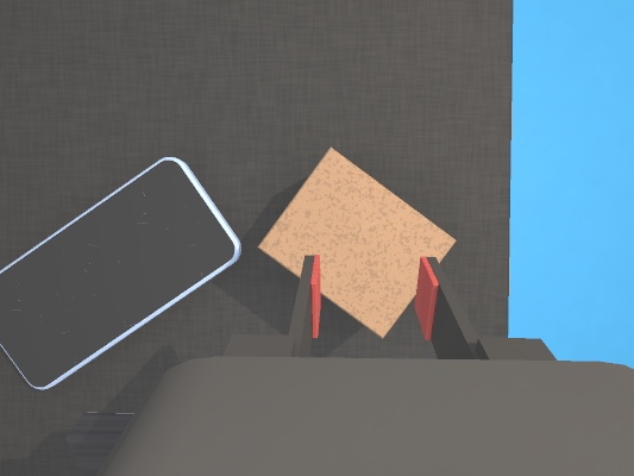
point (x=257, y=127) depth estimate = 218 mm
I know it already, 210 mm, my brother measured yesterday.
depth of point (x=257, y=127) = 210 mm
